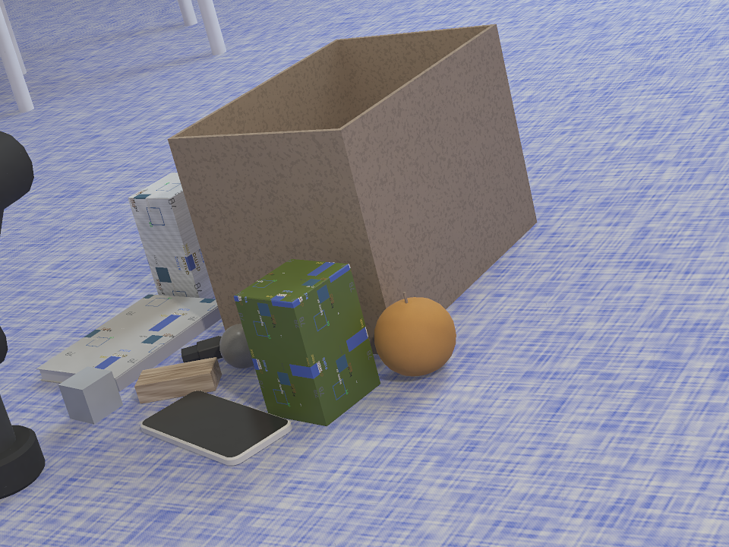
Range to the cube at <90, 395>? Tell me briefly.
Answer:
About 4 feet from the camera.
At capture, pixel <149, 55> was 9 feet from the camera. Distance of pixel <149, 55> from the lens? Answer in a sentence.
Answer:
It's 9 feet away.
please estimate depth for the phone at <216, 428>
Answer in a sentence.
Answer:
The camera is 4 feet from the phone at <216, 428>.
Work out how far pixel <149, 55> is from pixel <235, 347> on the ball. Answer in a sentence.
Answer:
I get 5 feet.
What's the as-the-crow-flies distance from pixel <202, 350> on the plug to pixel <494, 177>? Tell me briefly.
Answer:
Straight line: 1 foot.
